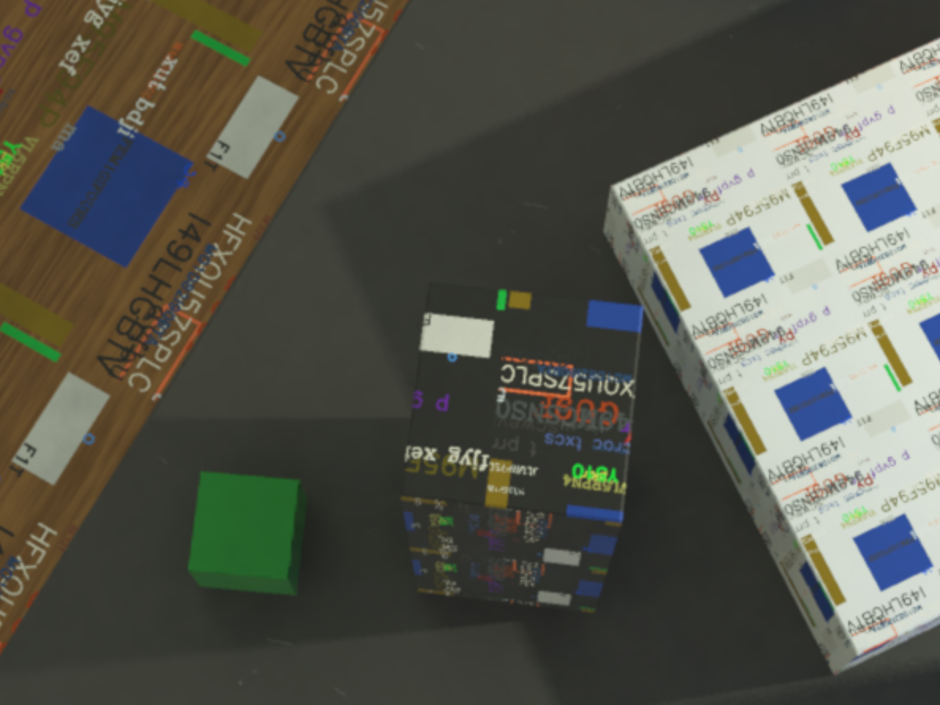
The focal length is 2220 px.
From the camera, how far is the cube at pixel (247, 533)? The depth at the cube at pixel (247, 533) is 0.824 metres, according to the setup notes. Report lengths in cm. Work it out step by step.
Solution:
Distance ≈ 82.4 cm (as stated)
No estimate is needed, so the answer is 82.4 cm.
